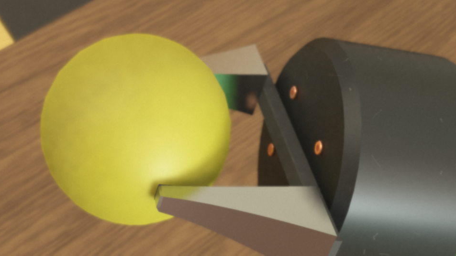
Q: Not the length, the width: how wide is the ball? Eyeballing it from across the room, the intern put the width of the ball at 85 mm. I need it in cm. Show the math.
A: Distance ~ 29.2 cm
Opposite edges: (60, 187), (209, 67)
Apparent size = sqrt((209 - 60)**2 + (187 - 67)**2) = 191 px
Focal length ~ 870 px
Real size = distance * apparent size / focal length = 29.2 * 191 / 870 = 6.4 cm
